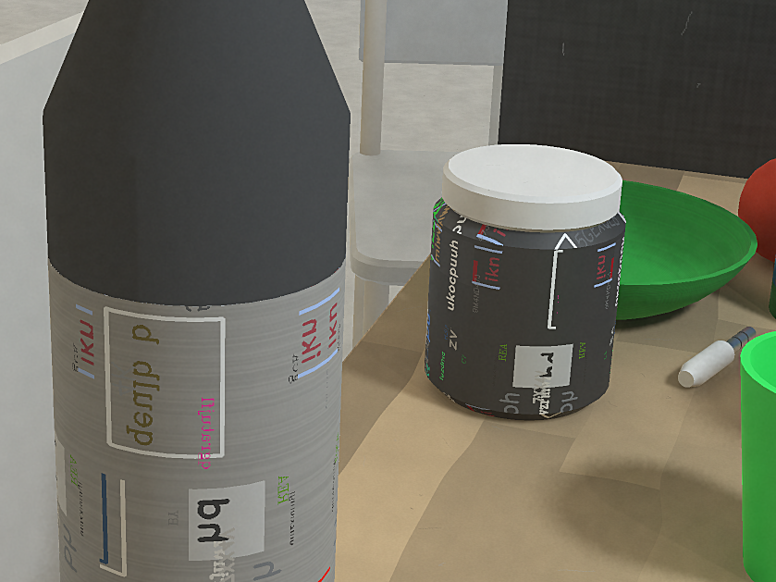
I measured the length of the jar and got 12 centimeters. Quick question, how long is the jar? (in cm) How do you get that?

Actual size = 12.0 cm, as given
So the length is 12.0 cm.
